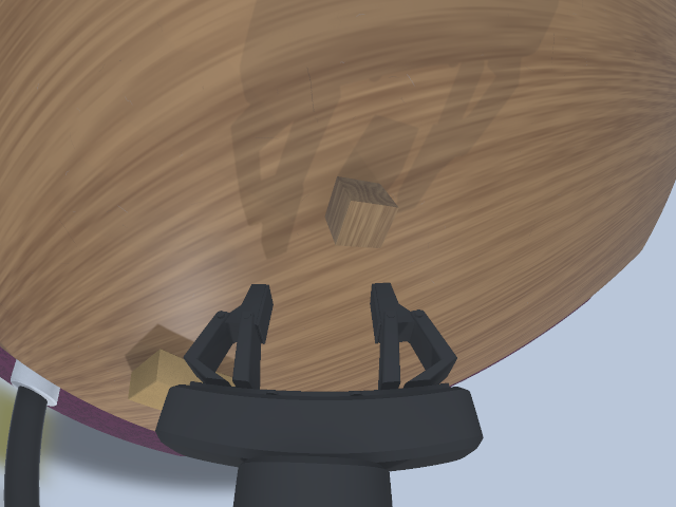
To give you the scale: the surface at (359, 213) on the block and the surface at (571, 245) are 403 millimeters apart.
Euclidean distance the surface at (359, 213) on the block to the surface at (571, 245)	403 millimeters
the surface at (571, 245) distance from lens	333 millimeters
